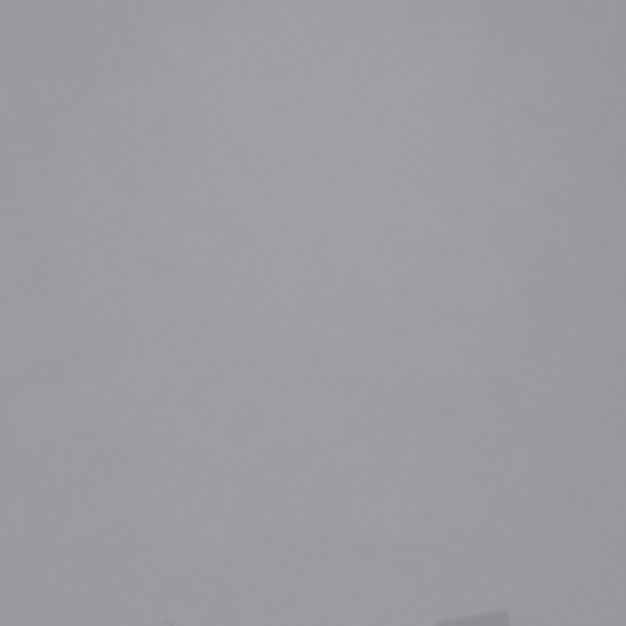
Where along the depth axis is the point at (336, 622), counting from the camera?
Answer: 17.5 cm.
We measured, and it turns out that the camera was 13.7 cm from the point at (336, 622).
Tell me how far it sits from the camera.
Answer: 13.7 cm.
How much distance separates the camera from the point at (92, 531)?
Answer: 13.3 cm.
